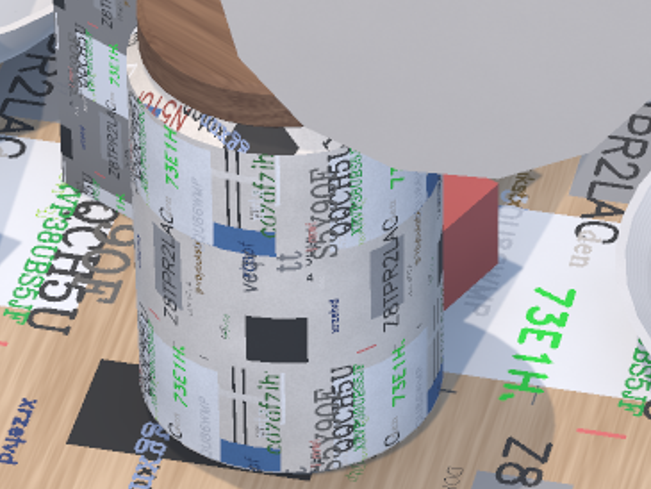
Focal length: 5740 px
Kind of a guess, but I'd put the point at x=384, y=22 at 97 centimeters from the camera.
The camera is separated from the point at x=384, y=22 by 121 centimeters.
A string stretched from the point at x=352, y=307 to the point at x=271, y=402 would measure 4 centimeters.
